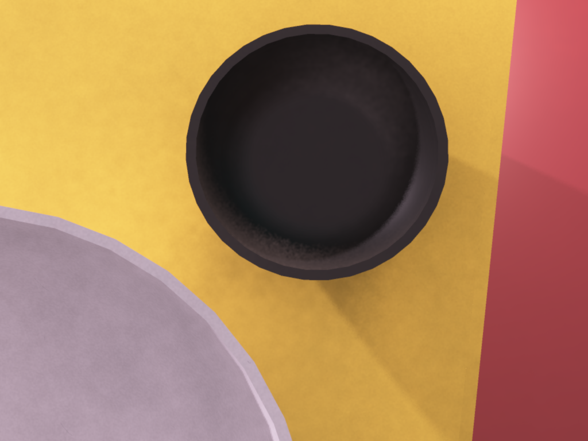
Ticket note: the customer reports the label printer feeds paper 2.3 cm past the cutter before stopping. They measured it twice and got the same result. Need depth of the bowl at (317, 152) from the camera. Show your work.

Real size ~ 7.7 cm
Edges: (186, 152), (448, 152)
Apparent size = 448 - 186 = 262 px
Focal length ~ 1150 px
Distance = focal length * real size / apparent size = 1150 * 7.7 / 262 = 33.8 cm
